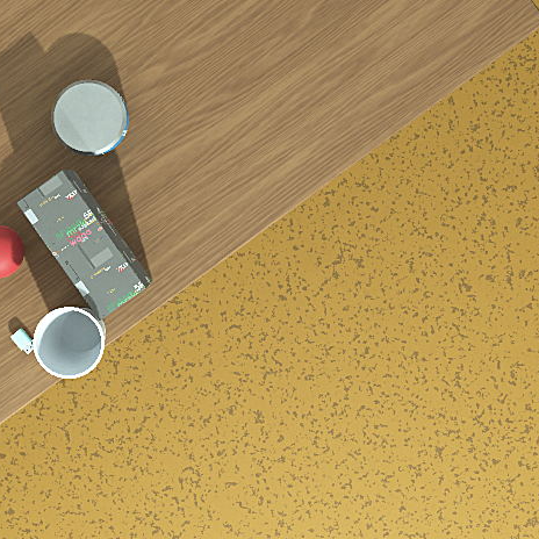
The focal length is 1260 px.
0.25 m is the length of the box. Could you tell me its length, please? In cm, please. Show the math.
Real size = 25.0 cm, as given
So the length is 25.0 cm.
